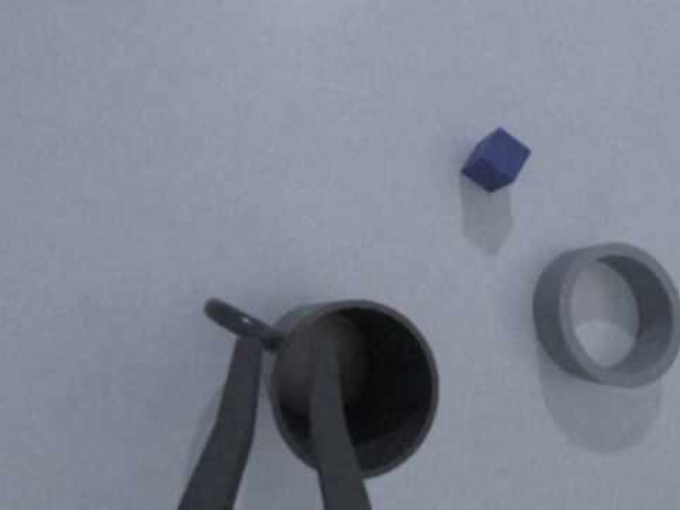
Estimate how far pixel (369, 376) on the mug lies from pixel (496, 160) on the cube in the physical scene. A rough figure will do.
About 6 inches.
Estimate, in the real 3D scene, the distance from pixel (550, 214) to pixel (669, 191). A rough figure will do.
My estimate is 4 inches.
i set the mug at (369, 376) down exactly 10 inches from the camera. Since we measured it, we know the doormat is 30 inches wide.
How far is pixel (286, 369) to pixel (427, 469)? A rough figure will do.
It comes to 4 inches.
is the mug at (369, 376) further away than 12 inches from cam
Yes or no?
no
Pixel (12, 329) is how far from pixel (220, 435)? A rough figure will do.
Straight line: 8 inches.
